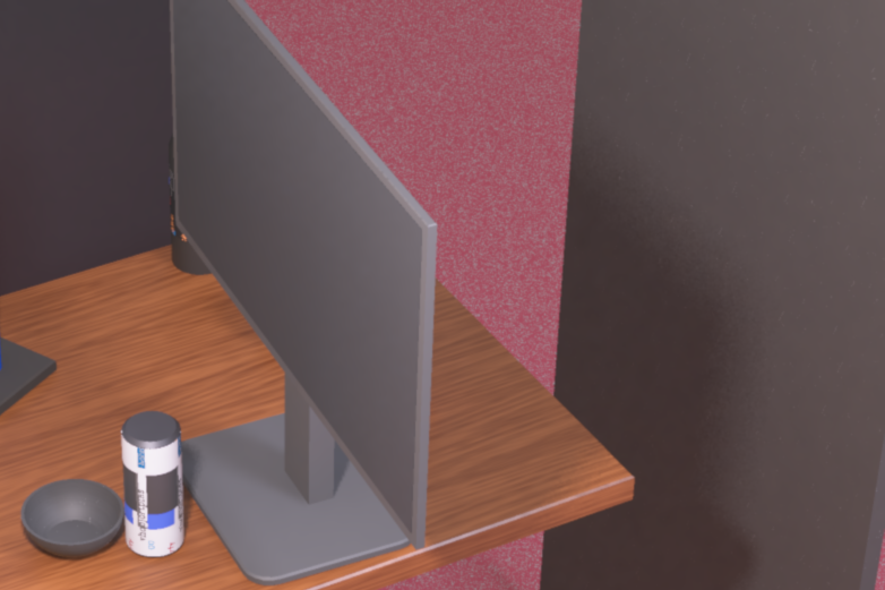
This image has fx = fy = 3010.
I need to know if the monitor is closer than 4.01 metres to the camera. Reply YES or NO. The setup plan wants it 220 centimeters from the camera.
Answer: YES
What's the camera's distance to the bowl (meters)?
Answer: Around 2.78 metres
